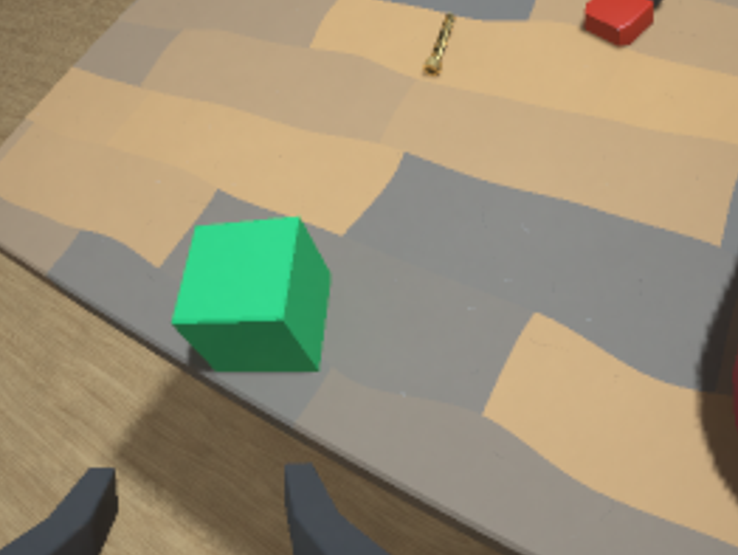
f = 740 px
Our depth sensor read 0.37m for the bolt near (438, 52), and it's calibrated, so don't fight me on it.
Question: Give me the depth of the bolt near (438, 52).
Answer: 0.37m

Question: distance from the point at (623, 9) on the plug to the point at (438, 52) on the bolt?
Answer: Approximately 0.1m

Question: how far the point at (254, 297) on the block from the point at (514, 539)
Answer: Approximately 0.128m

